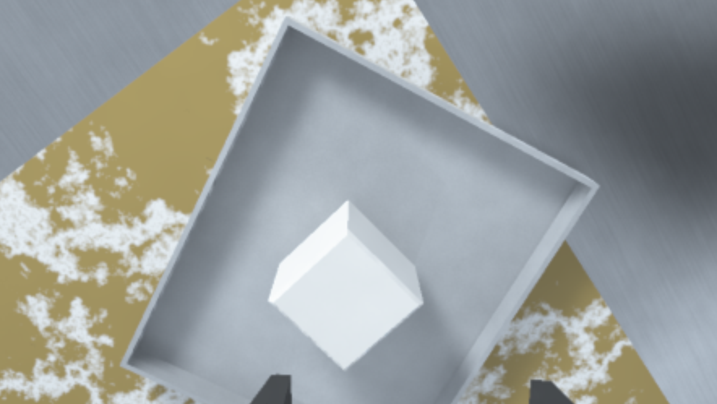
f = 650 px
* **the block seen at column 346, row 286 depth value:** 25.1 cm
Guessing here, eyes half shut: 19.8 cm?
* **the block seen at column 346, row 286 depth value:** 25.1 cm
